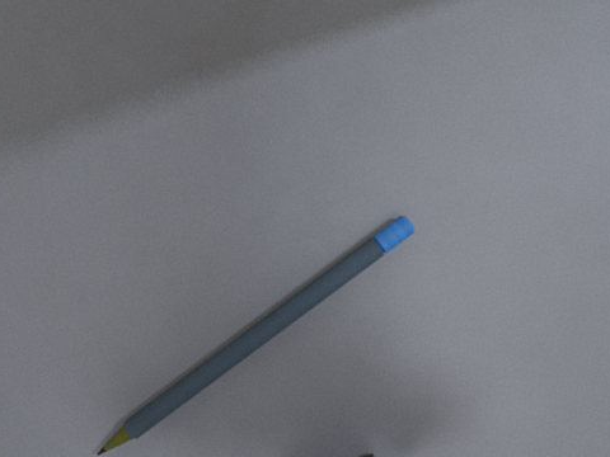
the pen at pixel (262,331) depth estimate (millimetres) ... 149
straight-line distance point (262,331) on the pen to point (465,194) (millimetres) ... 79
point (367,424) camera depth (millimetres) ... 154
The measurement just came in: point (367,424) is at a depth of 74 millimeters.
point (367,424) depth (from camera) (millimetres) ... 74
